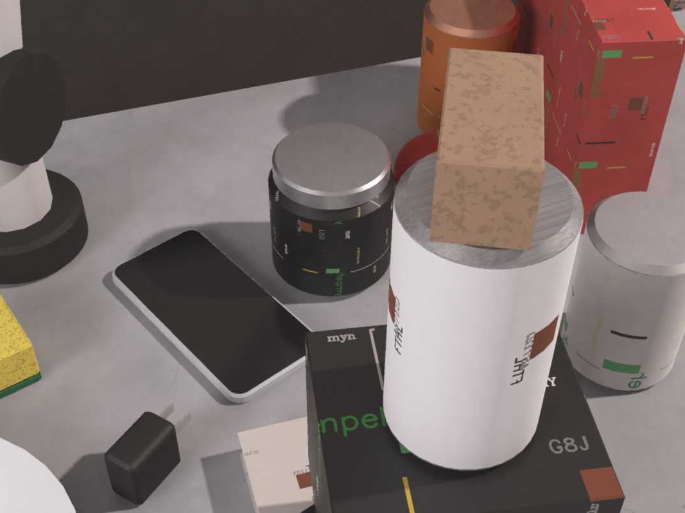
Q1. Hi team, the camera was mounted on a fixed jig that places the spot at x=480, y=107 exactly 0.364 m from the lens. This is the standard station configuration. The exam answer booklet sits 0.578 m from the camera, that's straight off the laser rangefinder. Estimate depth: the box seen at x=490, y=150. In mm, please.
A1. The depth is 346 mm.

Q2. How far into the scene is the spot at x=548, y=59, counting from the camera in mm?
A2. Depth: 846 mm.

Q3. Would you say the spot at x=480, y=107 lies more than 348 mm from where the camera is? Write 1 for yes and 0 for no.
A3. 1

